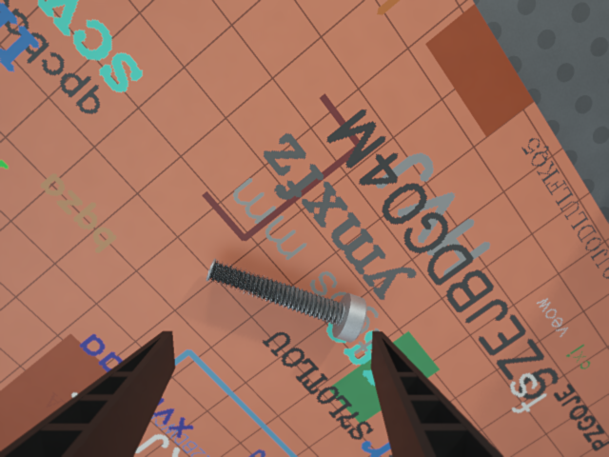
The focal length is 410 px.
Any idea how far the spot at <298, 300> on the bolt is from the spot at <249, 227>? They're about 4.3 cm apart.
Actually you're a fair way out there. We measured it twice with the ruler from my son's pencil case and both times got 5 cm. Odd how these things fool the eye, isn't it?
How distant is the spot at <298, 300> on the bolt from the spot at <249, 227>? You said it's 5 cm.
